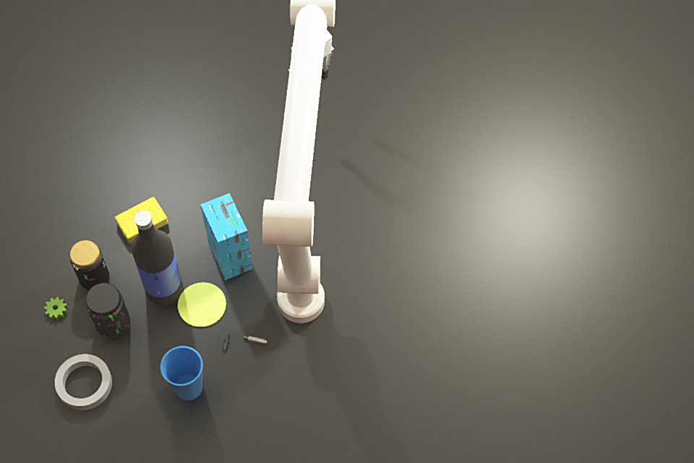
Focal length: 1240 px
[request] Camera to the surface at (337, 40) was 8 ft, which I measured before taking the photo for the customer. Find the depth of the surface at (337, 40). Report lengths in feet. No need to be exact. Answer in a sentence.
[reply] The depth of the surface at (337, 40) is 8 ft.
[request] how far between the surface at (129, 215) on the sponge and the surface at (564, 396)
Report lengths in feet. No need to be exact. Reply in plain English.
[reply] Straight-line distance, the surface at (129, 215) on the sponge to the surface at (564, 396): 3 ft.
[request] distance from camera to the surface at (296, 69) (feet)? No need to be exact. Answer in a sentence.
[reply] The depth of the surface at (296, 69) is 6 ft.
